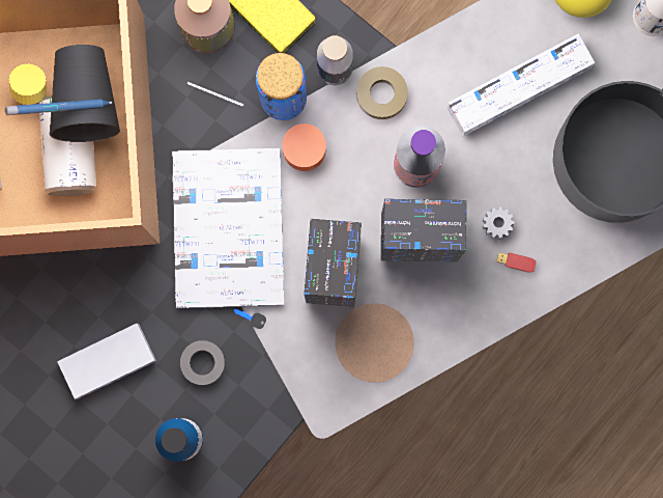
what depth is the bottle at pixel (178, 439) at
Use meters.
2.13 m
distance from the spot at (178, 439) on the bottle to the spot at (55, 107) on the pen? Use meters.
0.43 m
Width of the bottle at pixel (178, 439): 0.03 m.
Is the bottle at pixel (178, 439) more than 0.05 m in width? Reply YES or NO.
NO
